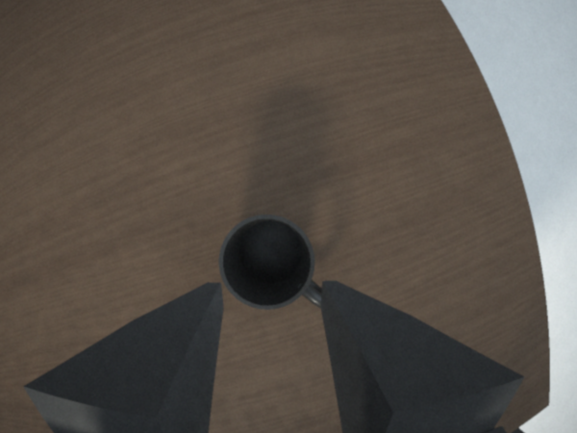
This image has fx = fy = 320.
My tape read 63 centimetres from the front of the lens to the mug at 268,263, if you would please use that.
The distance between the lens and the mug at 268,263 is 63 centimetres.
